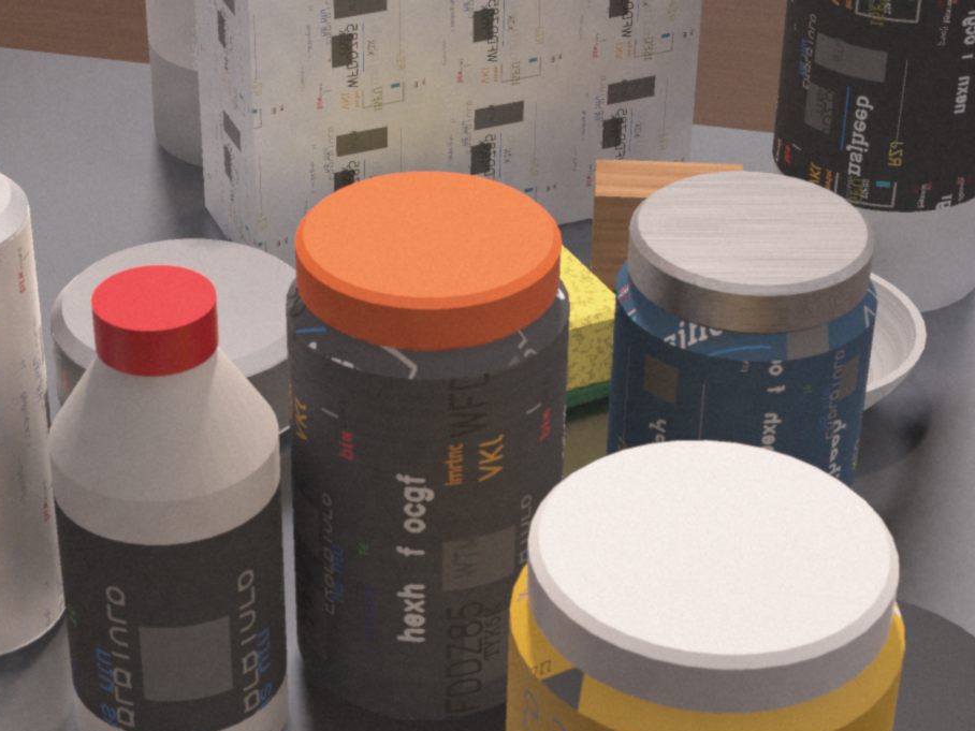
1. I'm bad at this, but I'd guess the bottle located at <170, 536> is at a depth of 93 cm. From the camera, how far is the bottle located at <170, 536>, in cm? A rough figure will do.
56 cm.
